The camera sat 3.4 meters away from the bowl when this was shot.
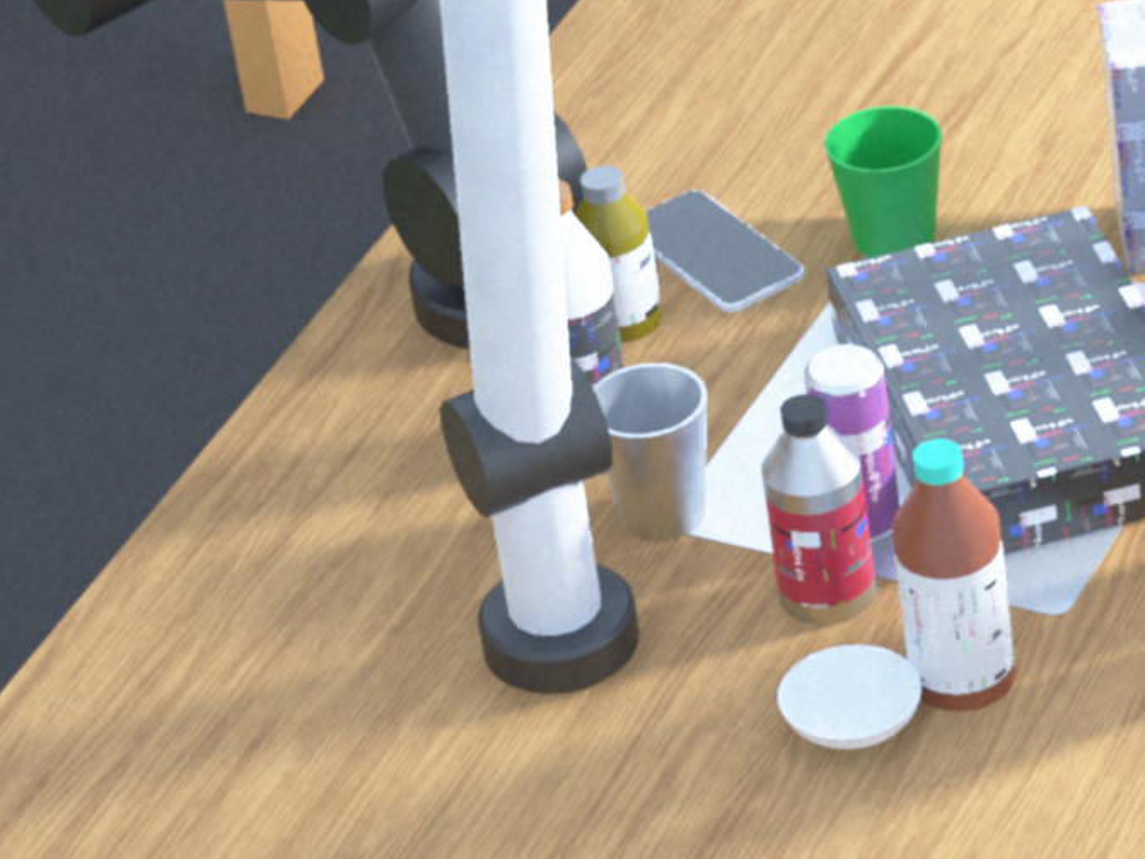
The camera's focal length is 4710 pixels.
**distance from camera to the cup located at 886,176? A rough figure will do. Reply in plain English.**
It's 3.8 meters away.

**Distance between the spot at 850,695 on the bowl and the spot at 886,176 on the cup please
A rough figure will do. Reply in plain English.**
0.5 meters

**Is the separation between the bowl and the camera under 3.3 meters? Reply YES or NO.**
NO

